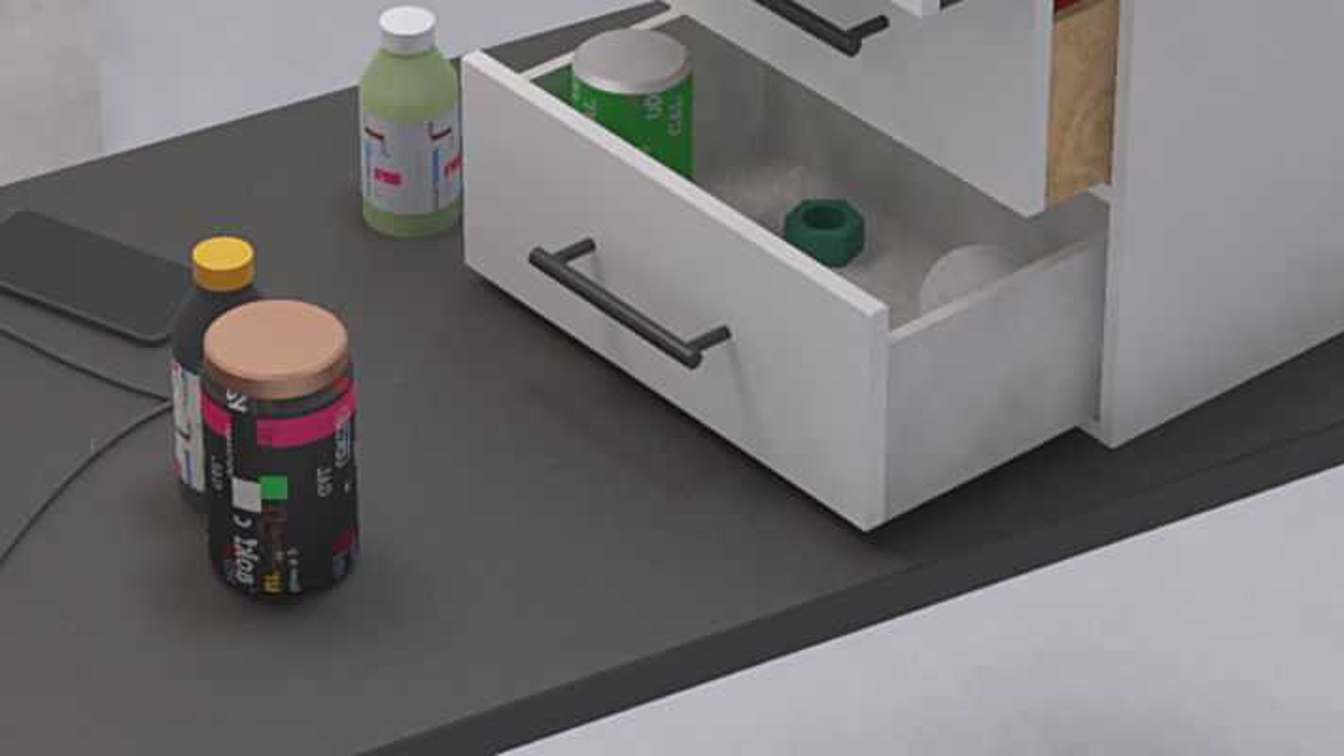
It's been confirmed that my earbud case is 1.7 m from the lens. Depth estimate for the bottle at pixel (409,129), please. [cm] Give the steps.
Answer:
Physical span ~ 13.2 cm
Edge pixels: (407, 8), (411, 235)
Span in the image = sqrt((411 - 407)**2 + (235 - 8)**2) = 227 px
Focal length ~ 5630 px
Depth = focal length * physical span / span in the image = 5630 * 13.2 / 227 = 327.4 cm
